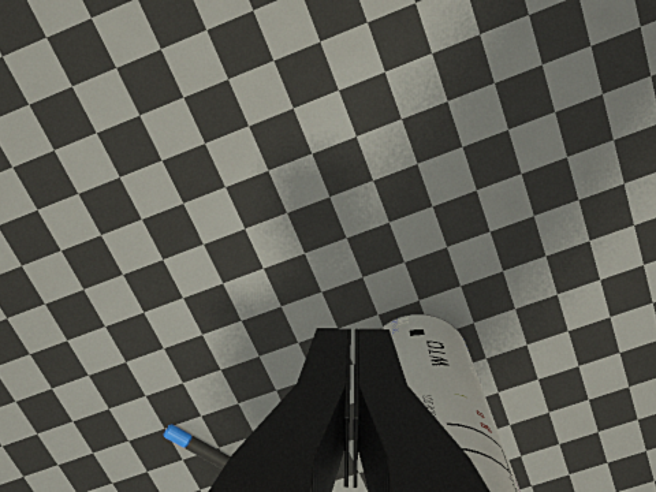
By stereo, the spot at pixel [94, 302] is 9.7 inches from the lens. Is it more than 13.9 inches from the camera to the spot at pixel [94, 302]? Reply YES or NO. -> NO
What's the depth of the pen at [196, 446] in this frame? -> 10.3 inches
